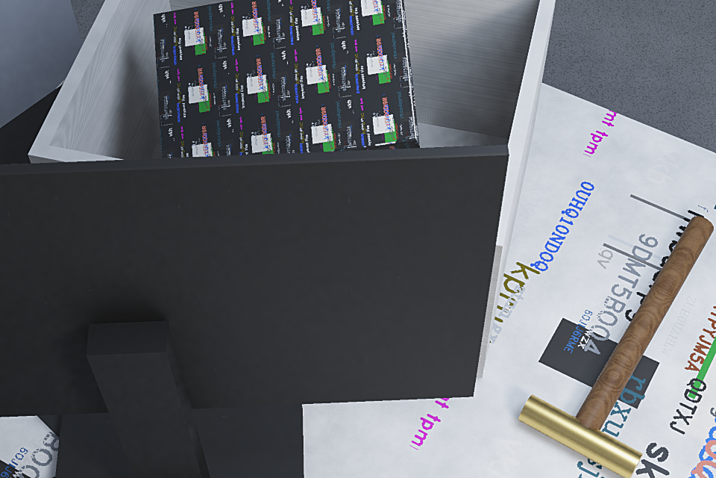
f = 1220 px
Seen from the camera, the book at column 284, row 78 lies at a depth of 42 inches.
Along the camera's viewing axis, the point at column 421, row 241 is 31 inches out.
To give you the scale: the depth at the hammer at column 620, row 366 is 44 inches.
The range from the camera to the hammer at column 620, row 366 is 44 inches.
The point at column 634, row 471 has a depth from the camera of 43 inches.
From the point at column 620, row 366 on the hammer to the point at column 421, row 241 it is 16 inches.
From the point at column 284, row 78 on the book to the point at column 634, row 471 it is 18 inches.
